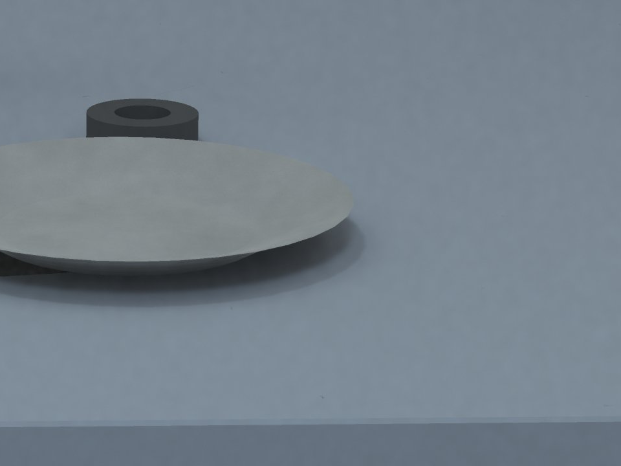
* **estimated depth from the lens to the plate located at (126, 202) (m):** 1.82
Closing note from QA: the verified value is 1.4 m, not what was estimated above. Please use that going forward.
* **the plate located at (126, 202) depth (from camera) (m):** 1.4
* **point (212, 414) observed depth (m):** 1.17
